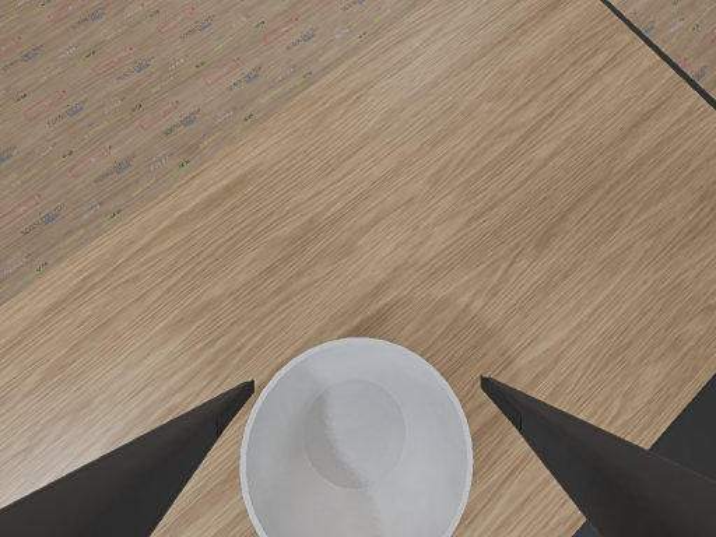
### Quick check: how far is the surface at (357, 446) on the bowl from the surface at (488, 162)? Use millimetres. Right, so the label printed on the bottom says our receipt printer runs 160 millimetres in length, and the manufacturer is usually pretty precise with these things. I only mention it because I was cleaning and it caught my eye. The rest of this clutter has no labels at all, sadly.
roughly 223 millimetres

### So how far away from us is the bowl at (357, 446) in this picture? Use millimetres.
roughly 211 millimetres

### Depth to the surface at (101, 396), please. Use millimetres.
roughly 211 millimetres

